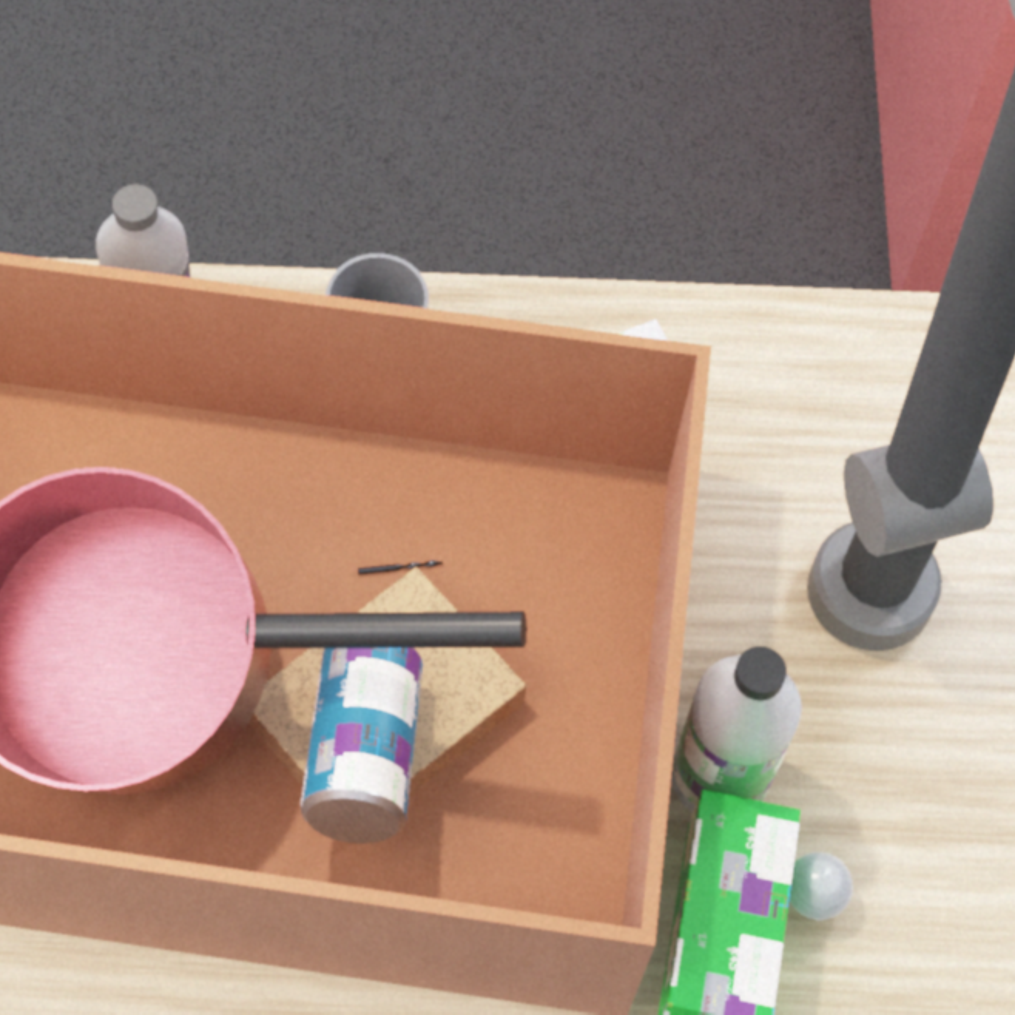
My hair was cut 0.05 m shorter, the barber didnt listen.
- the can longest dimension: 0.12 m
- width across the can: 0.06 m
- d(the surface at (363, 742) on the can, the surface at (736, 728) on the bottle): 0.23 m
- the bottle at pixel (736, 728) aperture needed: 0.06 m
